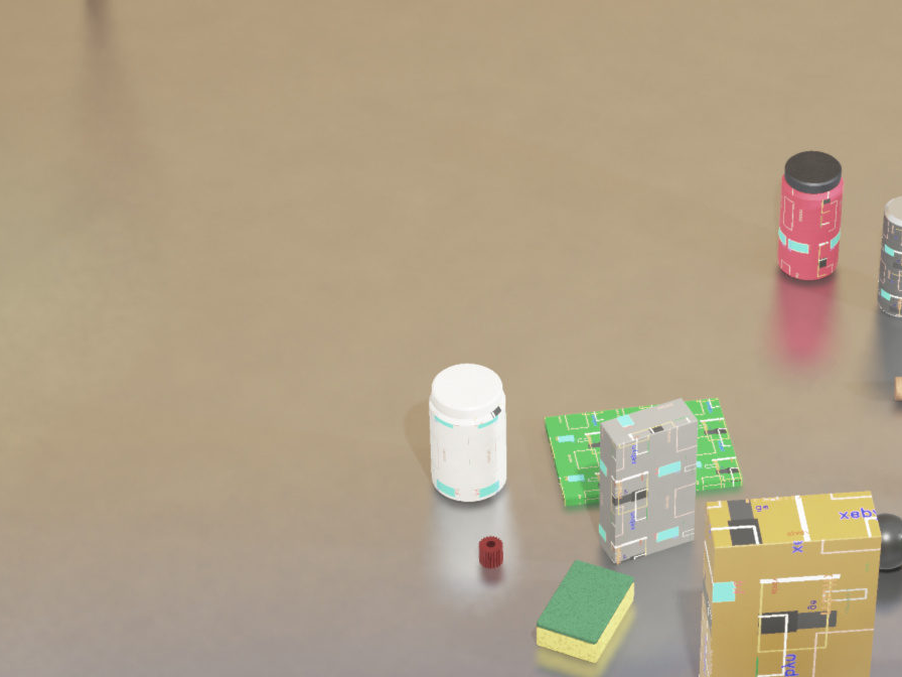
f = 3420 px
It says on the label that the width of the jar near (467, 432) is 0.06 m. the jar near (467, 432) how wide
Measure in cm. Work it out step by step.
Actual size = 6.0 cm (from the question)
Answer: 6.0 cm
